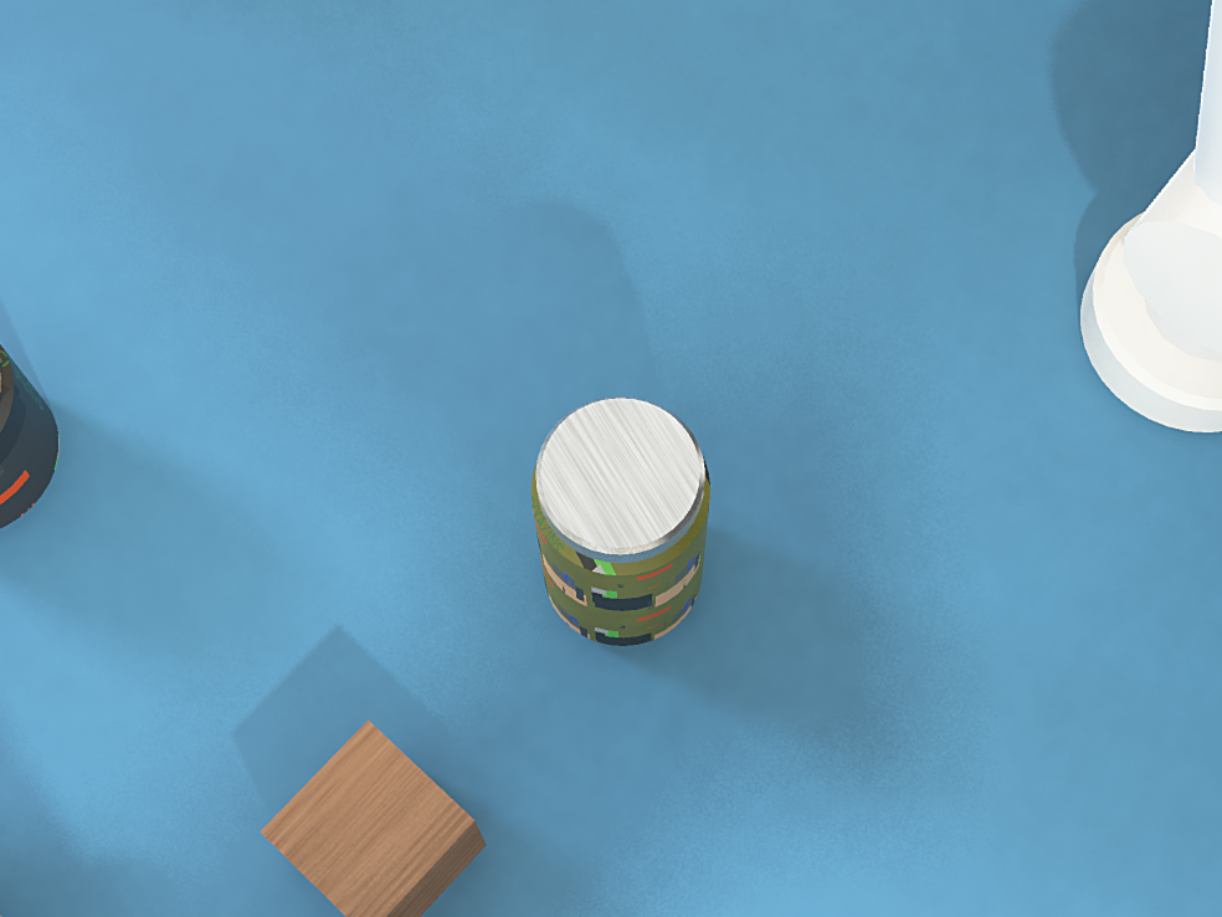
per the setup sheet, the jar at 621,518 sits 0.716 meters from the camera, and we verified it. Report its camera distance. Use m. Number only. 0.716
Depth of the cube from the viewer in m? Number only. 0.741
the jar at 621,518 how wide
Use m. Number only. 0.068
